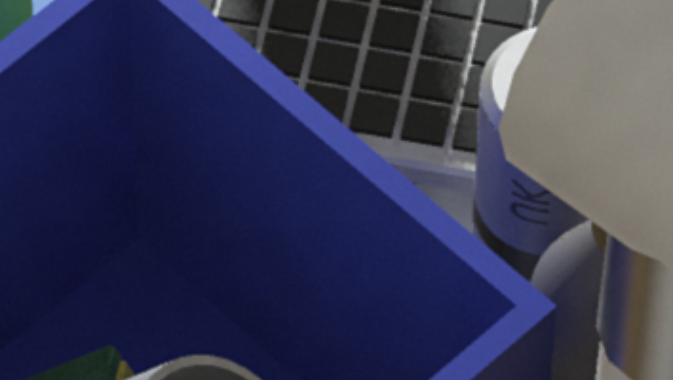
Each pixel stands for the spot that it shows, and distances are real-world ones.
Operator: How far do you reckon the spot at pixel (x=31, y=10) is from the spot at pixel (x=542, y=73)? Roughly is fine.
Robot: 2 feet
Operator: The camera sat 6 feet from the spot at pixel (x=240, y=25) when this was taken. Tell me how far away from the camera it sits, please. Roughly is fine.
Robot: 6 feet
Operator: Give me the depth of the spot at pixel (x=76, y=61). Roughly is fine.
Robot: 5 feet
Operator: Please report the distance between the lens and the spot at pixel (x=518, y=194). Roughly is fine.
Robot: 6 feet
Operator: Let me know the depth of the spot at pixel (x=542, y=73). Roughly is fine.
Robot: 4 feet
